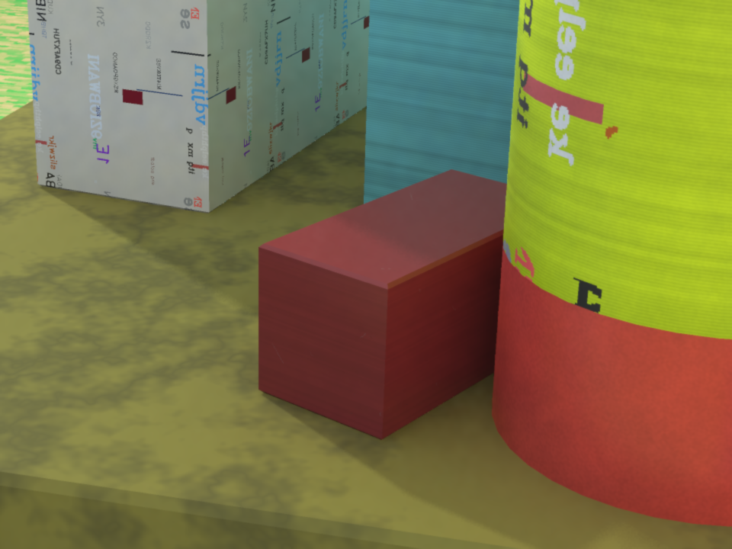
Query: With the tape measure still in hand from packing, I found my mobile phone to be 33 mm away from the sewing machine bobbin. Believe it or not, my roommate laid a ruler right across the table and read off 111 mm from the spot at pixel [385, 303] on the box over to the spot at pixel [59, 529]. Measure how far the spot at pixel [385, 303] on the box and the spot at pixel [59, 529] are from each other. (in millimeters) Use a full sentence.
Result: The Euclidean distance from the spot at pixel [385, 303] on the box to the spot at pixel [59, 529] measures 111 mm.
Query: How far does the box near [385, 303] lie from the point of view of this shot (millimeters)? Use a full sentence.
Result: The camera depth at the box near [385, 303] is 413 mm.
